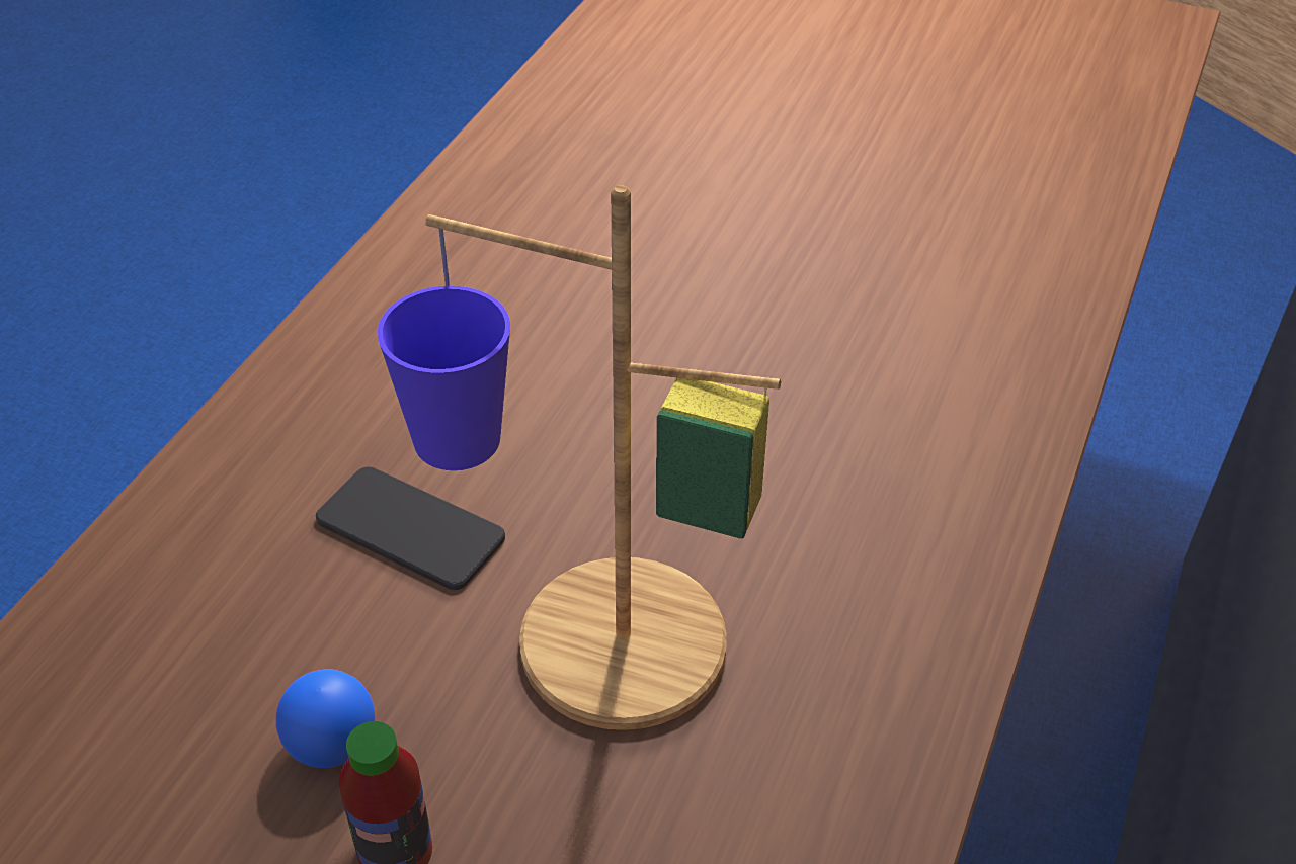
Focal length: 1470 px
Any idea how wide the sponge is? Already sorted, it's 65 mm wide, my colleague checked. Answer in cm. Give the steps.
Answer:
Actual size ≈ 6.5 cm (your figure)
So the width is 6.5 cm.
